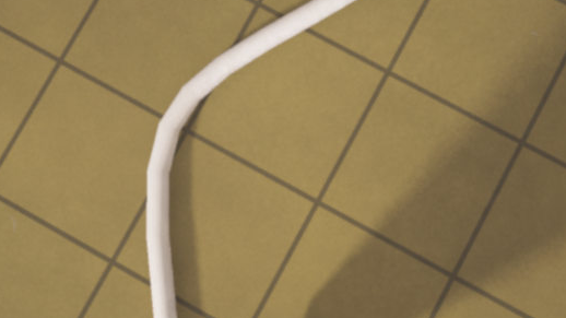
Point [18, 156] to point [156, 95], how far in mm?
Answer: 41 millimeters
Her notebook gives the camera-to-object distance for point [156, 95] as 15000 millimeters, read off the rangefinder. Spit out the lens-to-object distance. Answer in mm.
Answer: That 15000 millimeters doesn't fit this picture. I'd estimate 112 millimeters.
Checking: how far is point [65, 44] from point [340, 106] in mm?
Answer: 78 millimeters
